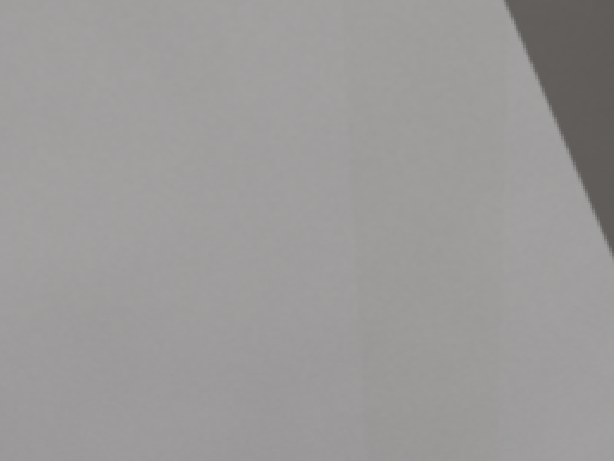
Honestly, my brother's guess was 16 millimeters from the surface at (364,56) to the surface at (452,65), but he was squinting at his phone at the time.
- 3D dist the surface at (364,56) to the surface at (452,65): 8 millimeters
